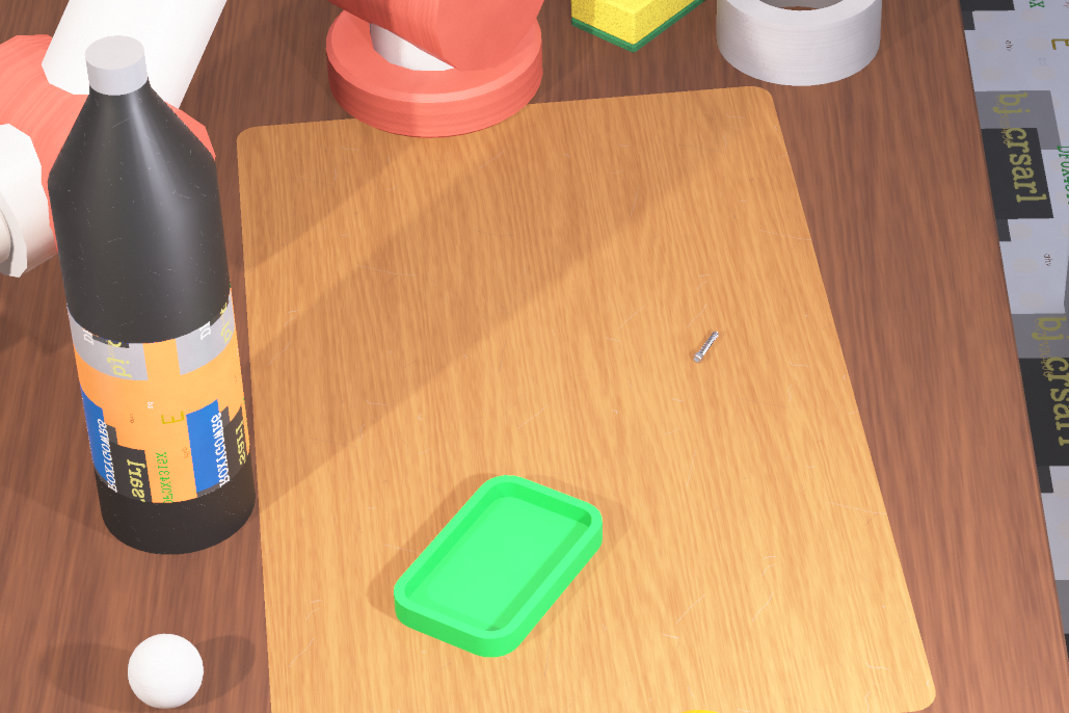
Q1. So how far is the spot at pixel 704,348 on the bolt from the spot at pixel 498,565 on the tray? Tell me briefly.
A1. My estimate is 0.7 ft.

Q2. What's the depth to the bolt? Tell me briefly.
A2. That's 6.3 ft.

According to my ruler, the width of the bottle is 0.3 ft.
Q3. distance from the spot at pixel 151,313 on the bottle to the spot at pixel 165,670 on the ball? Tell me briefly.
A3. Straight line: 0.6 ft.

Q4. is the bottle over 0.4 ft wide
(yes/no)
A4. No.

